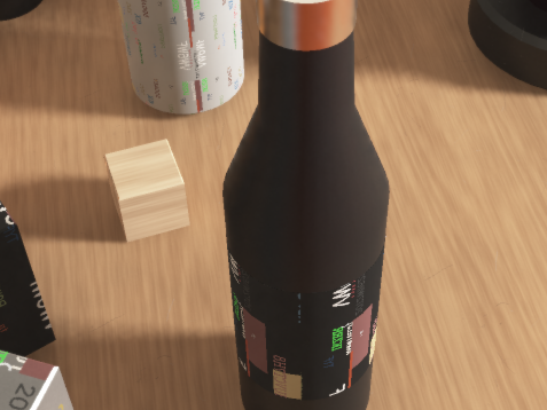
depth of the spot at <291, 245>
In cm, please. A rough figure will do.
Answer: 34 cm
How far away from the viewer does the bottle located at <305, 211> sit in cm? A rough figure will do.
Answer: 33 cm
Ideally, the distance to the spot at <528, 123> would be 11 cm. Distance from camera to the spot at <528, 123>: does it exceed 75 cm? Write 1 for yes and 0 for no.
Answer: 0
